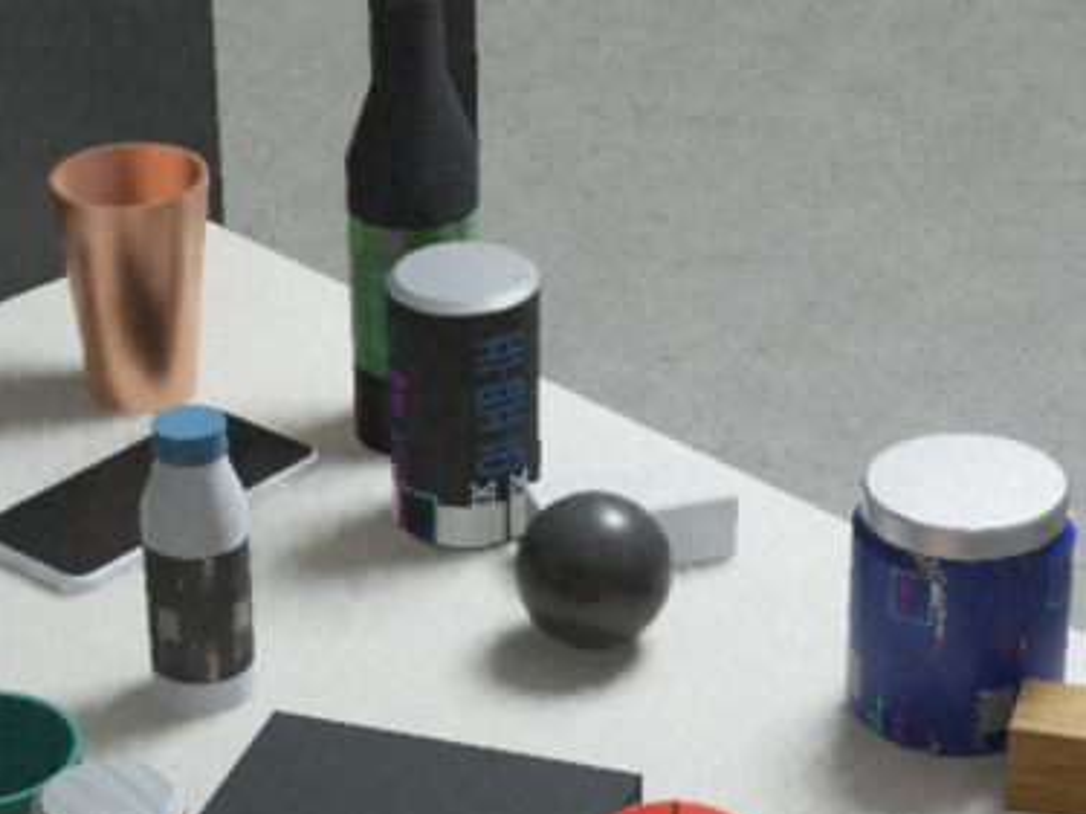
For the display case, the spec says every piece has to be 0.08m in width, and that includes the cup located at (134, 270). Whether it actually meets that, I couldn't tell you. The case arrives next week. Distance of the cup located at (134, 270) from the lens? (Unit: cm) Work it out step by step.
Actual span ≈ 6.2 cm
Endpoints: (68, 278), (201, 278)
Span in the image = 201 − 68 = 133 px
Focal length ≈ 3930 px
Distance from the camera = focal length × actual span ÷ span in the image = 3930 × 6.2 ÷ 133 = 183.2 cm
